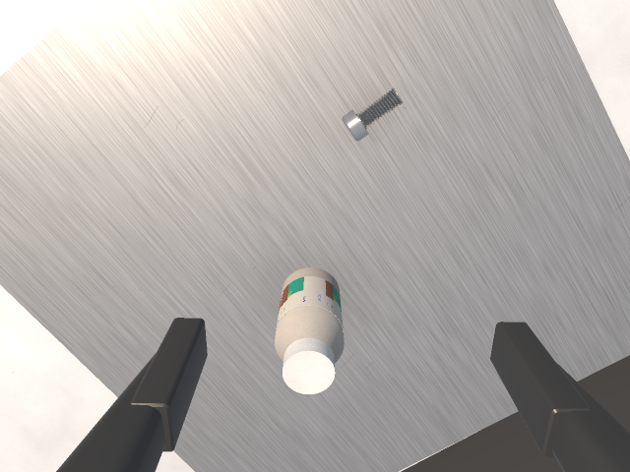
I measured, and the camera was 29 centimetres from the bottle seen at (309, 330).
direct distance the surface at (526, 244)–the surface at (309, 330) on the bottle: 17.6 centimetres
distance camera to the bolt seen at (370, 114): 30.8 centimetres
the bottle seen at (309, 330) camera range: 29 centimetres
